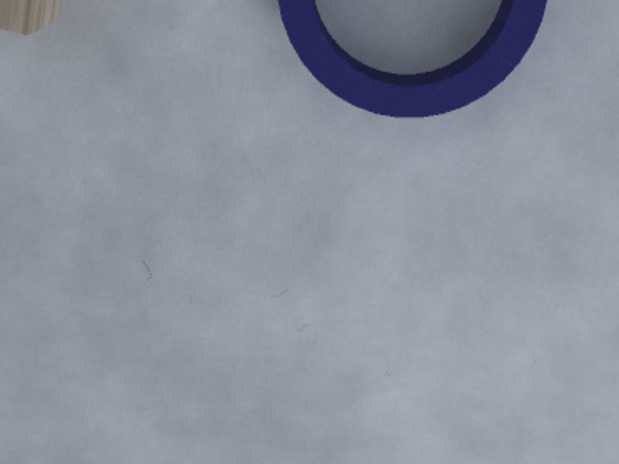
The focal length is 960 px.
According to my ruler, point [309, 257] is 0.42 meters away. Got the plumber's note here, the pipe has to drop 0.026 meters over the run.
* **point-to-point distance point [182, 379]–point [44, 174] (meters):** 0.111
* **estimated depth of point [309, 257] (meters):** 0.42
